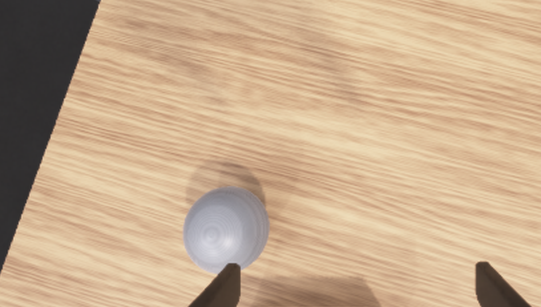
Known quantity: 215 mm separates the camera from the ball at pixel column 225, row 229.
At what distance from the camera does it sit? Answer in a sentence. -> The range from the camera to the ball at pixel column 225, row 229 is 215 mm.
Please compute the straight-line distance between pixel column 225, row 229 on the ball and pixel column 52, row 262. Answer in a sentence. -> The straight-line distance between pixel column 225, row 229 on the ball and pixel column 52, row 262 is 124 mm.
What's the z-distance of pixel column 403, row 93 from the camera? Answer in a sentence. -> Along the camera's viewing axis, pixel column 403, row 93 is 236 mm out.
